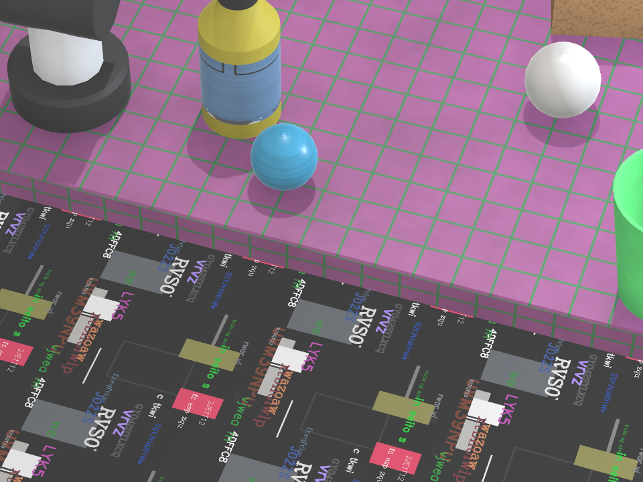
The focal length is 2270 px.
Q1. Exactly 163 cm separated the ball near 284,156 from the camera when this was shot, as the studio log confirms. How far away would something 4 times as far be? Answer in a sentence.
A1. That would be 652 cm.

